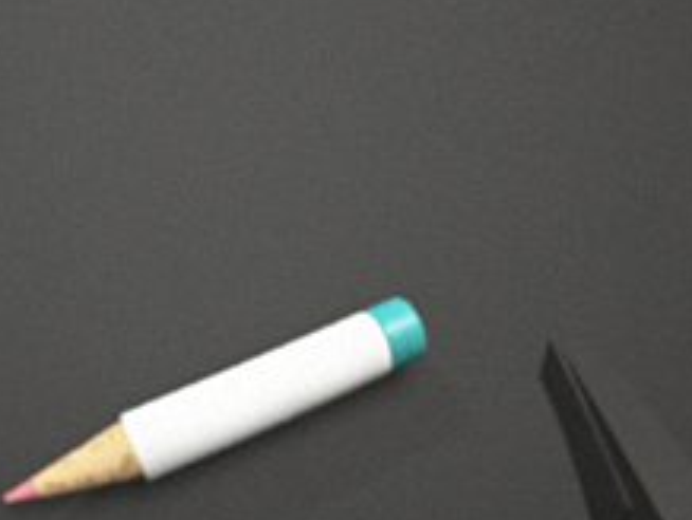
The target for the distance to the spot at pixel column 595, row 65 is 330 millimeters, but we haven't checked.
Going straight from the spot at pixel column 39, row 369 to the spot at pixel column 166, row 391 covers 35 millimeters.
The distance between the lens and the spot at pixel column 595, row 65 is 267 millimeters.
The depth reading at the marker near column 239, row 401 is 182 millimeters.
